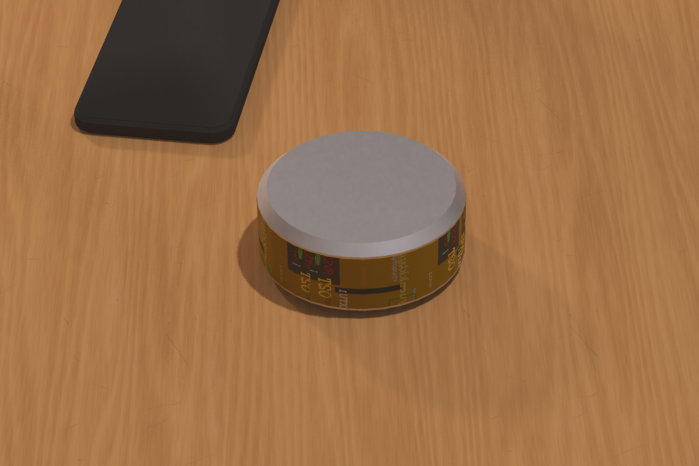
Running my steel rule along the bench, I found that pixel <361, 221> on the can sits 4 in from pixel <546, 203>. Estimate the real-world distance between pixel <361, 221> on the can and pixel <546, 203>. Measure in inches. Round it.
4 in, going by the figure you gave.

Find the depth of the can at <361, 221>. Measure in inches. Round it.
The depth is 38 in.

